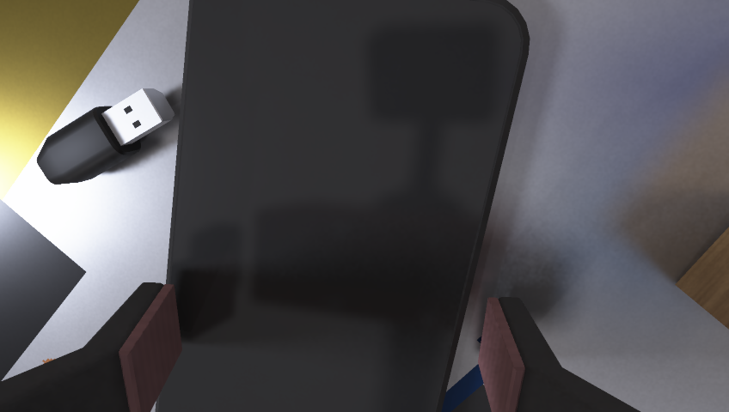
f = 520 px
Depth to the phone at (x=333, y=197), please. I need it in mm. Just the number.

114

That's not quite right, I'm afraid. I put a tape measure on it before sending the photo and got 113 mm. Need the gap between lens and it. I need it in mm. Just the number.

113

